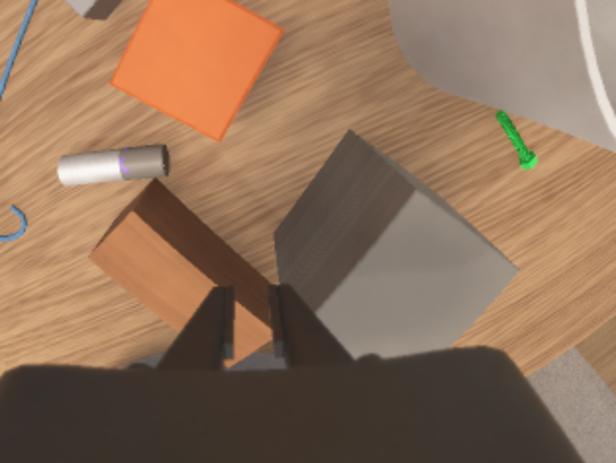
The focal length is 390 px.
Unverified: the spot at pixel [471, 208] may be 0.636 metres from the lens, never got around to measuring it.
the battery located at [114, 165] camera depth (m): 0.149
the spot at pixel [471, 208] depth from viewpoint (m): 0.199
